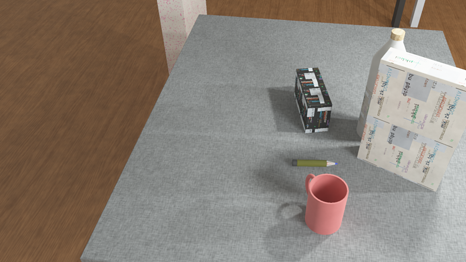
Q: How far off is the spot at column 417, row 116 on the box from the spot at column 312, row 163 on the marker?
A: ~0.281 m
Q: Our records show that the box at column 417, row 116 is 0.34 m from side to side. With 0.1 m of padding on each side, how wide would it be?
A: 0.54 m
